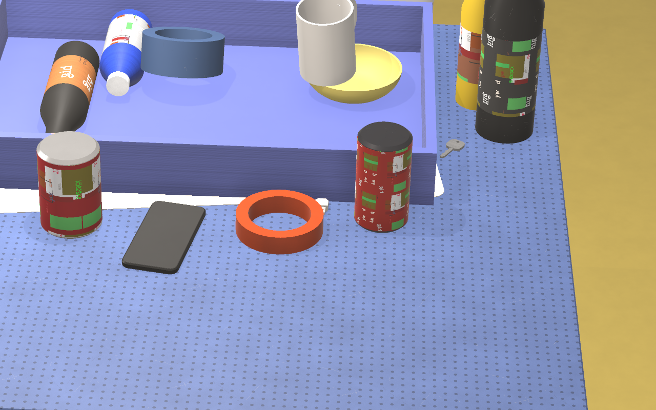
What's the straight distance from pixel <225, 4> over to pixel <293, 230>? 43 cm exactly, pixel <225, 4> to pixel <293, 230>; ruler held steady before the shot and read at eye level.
Straight line: 43 cm.

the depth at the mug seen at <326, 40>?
227 cm.

